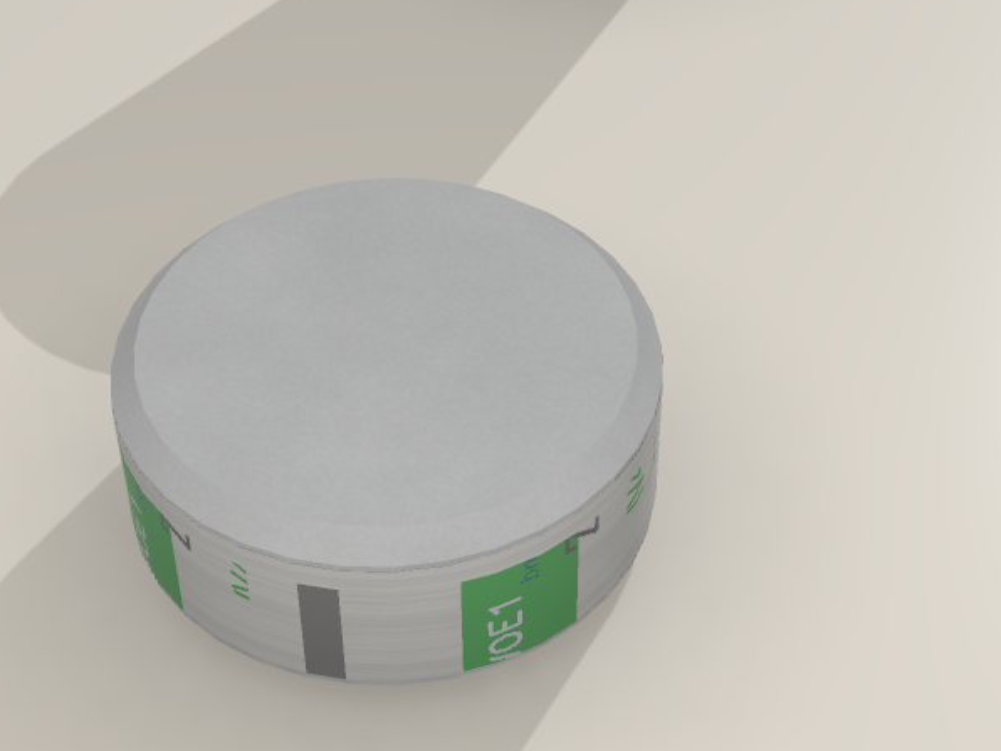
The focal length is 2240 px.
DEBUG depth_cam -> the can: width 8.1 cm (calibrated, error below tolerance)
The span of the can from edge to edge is 8.1 cm.
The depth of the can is 33 cm.
